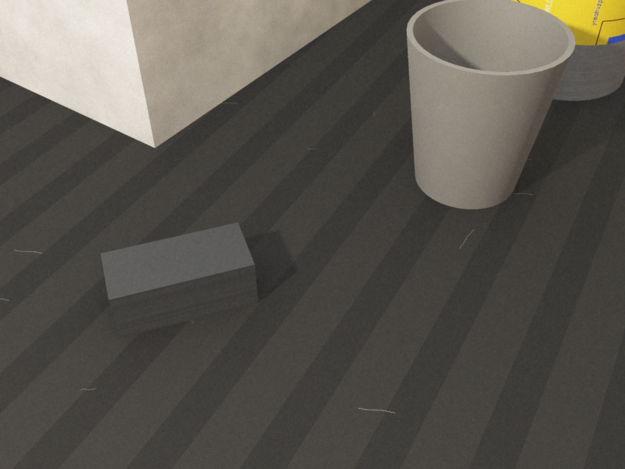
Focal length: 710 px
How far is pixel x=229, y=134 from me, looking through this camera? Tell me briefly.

Maybe 17.4 in.

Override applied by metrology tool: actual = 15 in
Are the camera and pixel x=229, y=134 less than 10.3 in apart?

No

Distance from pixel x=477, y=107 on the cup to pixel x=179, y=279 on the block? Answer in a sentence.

It comes to 5.4 in.

